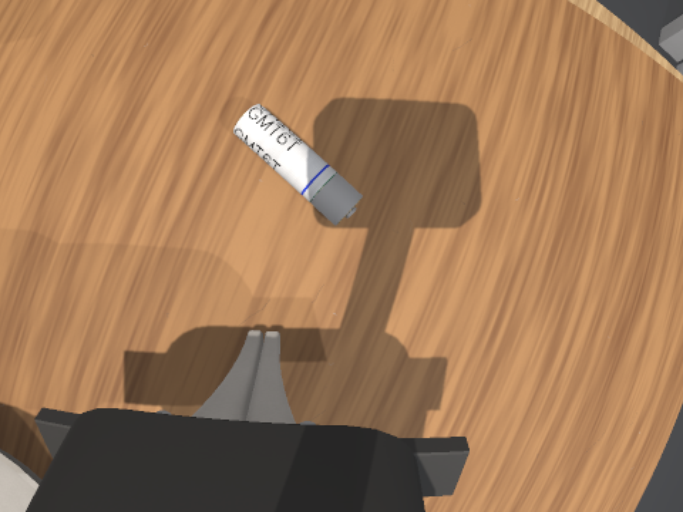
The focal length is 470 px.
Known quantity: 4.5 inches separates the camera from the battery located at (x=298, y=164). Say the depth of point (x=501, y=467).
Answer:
5.1 inches
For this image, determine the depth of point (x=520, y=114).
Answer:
5.3 inches
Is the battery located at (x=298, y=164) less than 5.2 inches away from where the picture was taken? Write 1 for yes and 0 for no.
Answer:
1
